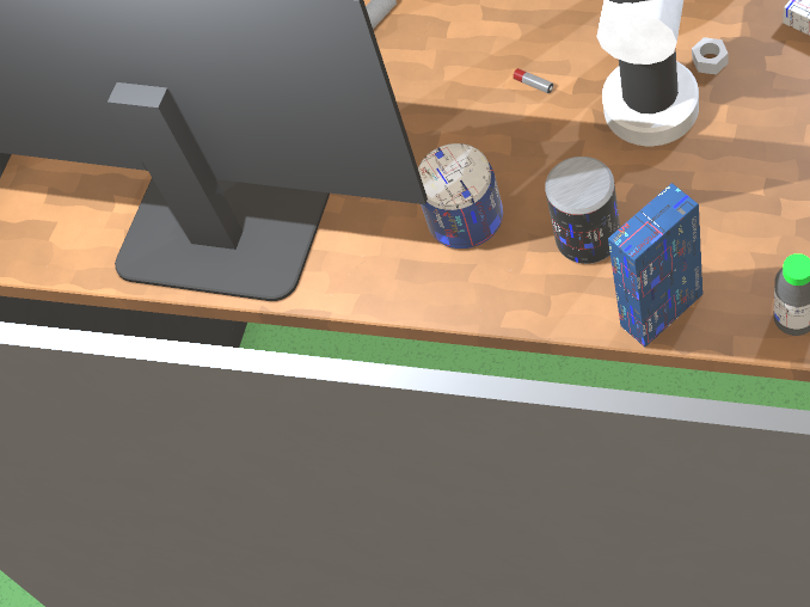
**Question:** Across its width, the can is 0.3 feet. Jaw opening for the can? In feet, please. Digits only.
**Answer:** 0.3

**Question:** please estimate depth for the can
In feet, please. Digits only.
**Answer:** 6.3

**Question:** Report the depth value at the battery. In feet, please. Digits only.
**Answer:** 7.3

